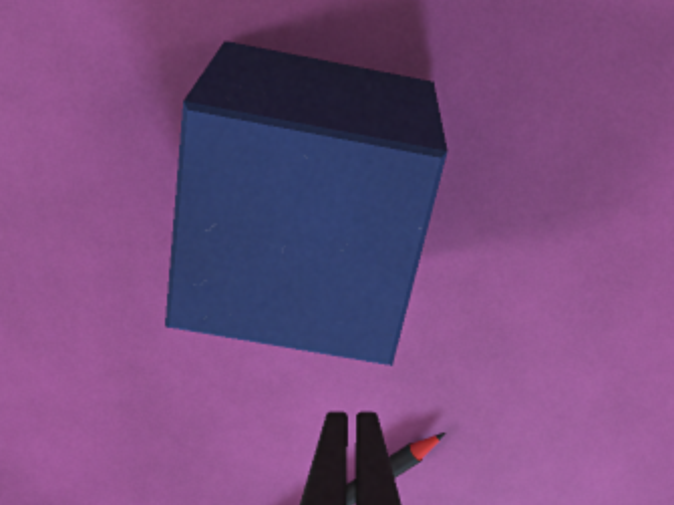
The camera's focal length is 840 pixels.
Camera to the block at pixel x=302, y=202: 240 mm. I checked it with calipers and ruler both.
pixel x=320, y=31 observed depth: 291 mm.
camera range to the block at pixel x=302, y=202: 240 mm.
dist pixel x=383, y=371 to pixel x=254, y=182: 142 mm.
